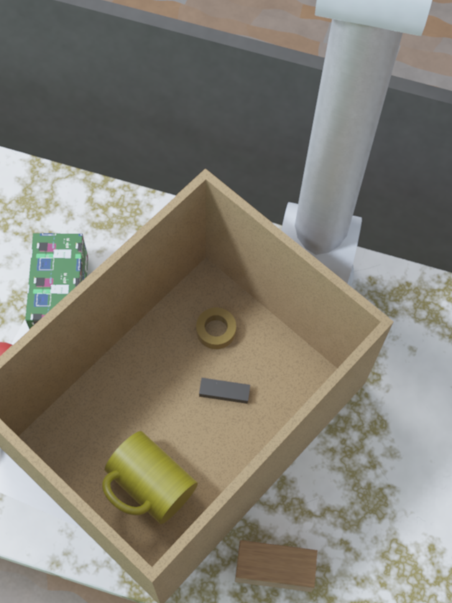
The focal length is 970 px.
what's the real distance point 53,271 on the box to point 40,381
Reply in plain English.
Straight-line distance, point 53,271 on the box to point 40,381: 167 millimetres.

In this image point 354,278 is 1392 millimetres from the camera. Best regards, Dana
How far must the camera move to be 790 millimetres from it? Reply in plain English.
It works out to 602 millimetres.

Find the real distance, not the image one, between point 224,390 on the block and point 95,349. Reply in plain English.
The Euclidean distance from point 224,390 on the block to point 95,349 measures 181 millimetres.

